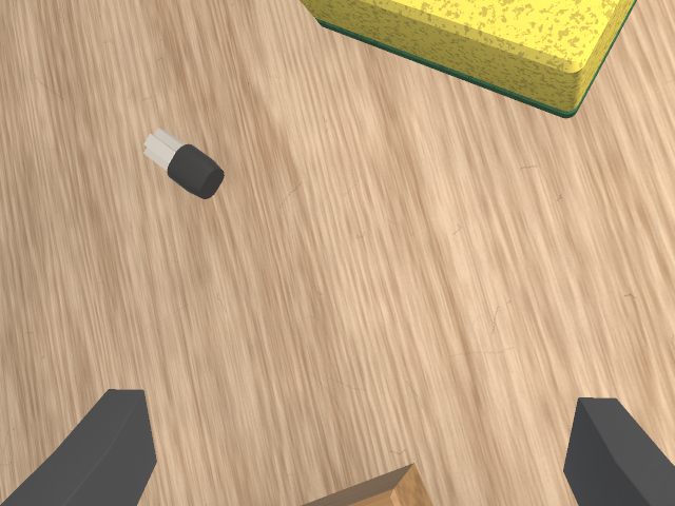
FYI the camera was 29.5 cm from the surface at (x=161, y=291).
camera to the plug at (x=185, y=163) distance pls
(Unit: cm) 27.7 cm
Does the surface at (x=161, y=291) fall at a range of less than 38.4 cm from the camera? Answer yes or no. yes
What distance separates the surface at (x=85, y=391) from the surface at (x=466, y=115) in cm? 25.2 cm
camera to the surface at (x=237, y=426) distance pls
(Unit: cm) 27.3 cm
